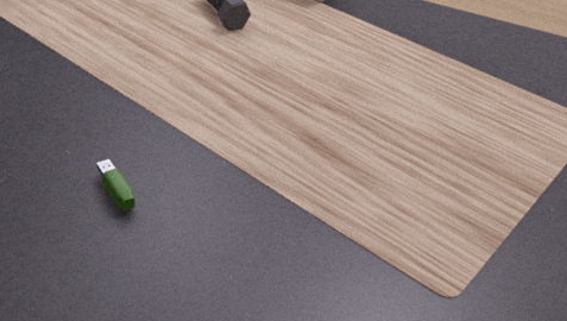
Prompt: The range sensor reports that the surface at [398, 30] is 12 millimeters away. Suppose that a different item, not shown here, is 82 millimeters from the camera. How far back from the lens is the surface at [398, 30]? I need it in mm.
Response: That 12 millimeters doesn't fit this picture. I'd estimate 582 millimeters.

